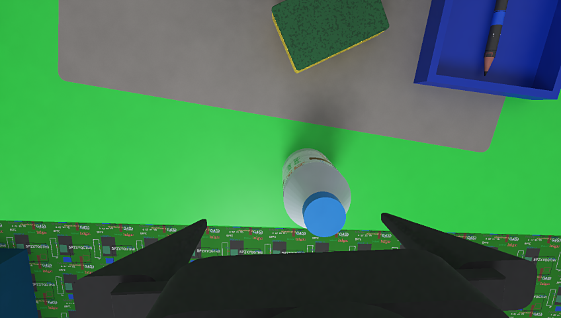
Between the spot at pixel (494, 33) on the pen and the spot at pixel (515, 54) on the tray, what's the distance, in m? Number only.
0.038
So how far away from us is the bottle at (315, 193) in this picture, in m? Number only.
0.202
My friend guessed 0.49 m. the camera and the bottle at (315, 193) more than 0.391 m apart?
no
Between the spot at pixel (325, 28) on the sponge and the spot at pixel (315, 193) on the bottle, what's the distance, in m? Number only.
0.161
